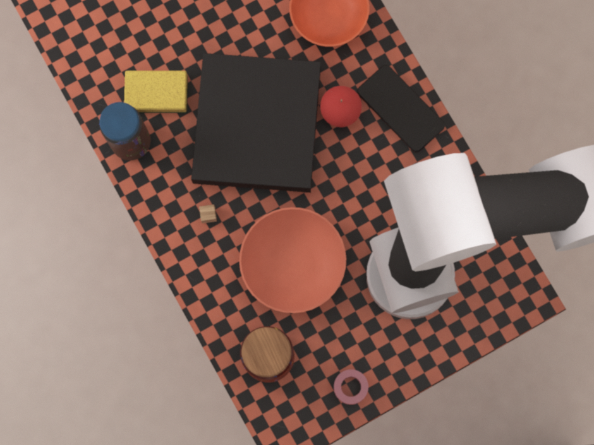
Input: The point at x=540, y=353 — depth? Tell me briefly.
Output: Estimated at 3.09 meters.
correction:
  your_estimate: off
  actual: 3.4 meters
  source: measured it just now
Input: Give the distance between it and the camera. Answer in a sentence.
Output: That's 3.4 meters.
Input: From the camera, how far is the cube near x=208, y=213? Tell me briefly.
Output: 2.62 meters from the camera.
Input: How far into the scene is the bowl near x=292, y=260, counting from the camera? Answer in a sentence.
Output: The depth is 2.63 meters.
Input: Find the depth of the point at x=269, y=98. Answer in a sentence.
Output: The camera is 2.64 meters from the point at x=269, y=98.
